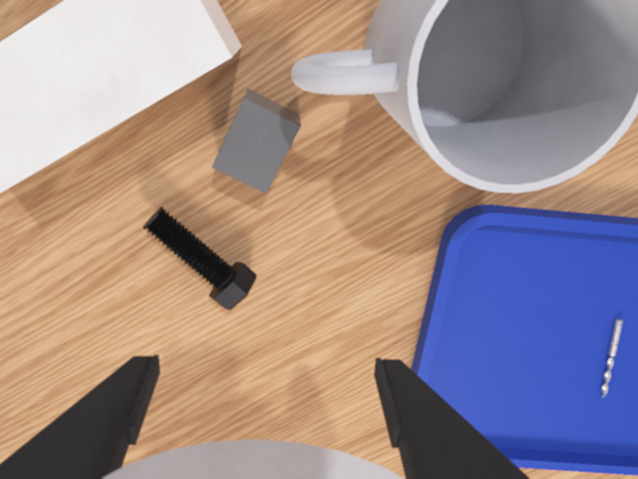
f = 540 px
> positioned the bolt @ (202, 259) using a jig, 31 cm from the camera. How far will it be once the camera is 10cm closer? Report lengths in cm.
21
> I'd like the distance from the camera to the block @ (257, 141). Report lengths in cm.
27.3
